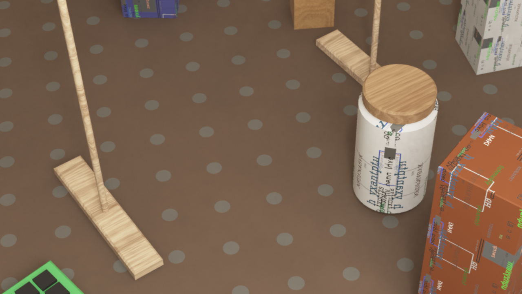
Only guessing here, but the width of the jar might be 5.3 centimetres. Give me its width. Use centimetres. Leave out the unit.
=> 6.9
